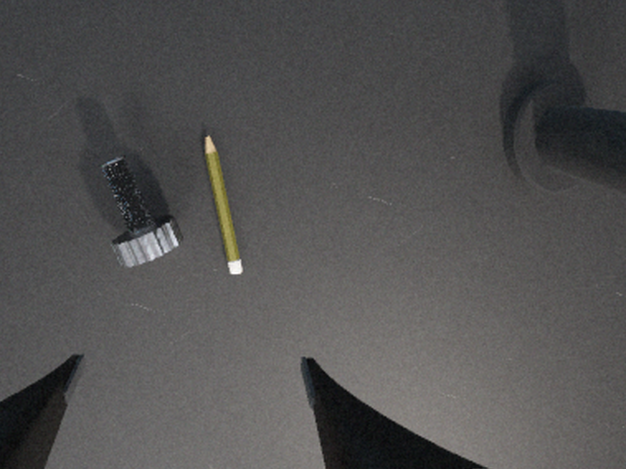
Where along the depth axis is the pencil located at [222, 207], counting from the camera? 340 millimetres.
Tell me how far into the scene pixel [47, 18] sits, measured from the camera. 290 millimetres.
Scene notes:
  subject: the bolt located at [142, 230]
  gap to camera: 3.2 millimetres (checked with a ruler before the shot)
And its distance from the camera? I think there's been a mix-up: it looks like 312 millimetres, not 3.2 millimetres.
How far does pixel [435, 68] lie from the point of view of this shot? 342 millimetres.
